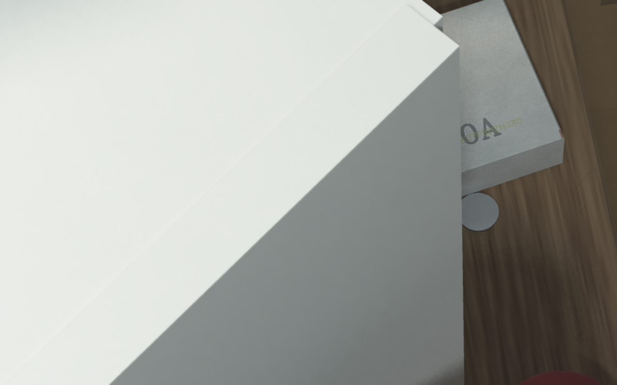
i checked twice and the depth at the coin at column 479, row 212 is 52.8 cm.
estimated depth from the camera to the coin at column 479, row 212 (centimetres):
52.8
